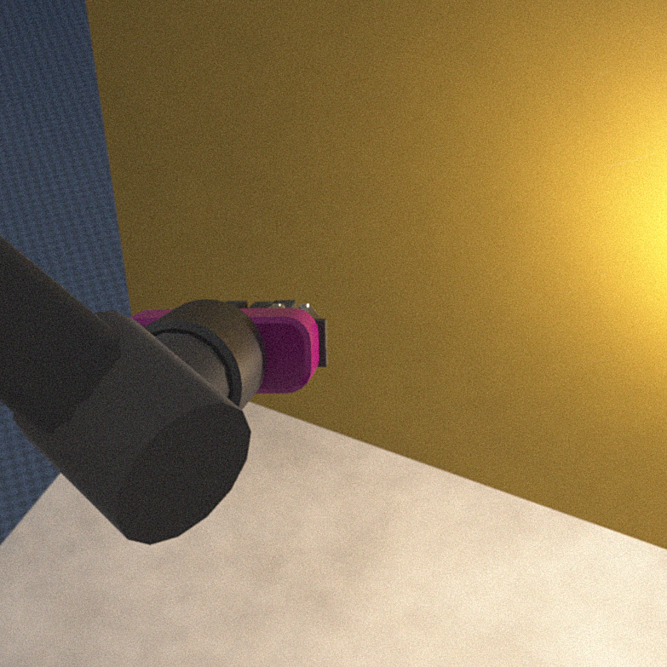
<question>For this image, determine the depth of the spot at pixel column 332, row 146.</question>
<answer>Approximately 95.8 cm.</answer>
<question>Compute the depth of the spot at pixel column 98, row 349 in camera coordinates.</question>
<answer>45.5 cm, roughly.</answer>
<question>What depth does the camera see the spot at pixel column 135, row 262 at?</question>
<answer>113.8 cm.</answer>
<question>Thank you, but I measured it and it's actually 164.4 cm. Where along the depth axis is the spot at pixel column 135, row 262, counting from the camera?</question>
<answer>Using the given value, 164.4 cm.</answer>
